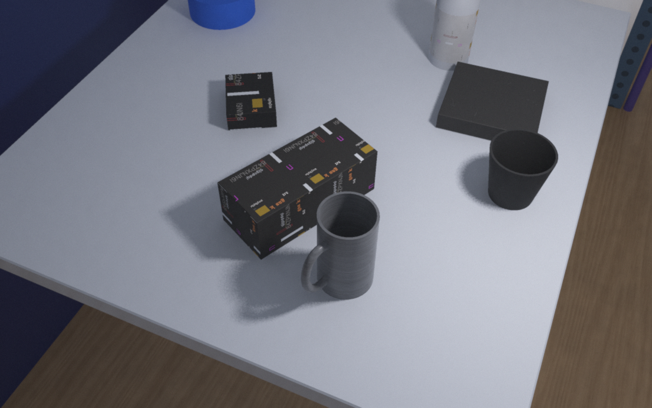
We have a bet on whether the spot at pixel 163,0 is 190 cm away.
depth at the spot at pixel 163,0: 153 cm
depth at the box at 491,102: 97.8 cm
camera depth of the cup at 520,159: 89 cm
